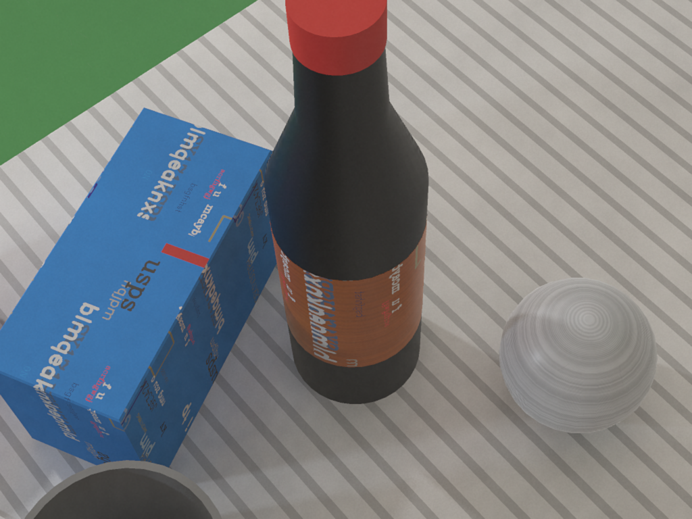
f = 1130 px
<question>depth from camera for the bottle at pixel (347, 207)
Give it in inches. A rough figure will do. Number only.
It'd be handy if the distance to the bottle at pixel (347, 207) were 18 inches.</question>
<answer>15</answer>
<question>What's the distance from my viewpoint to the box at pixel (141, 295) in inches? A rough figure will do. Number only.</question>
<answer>18</answer>
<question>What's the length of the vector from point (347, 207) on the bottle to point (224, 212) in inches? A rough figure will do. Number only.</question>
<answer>4</answer>
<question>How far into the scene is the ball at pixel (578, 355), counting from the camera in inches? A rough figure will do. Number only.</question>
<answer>18</answer>
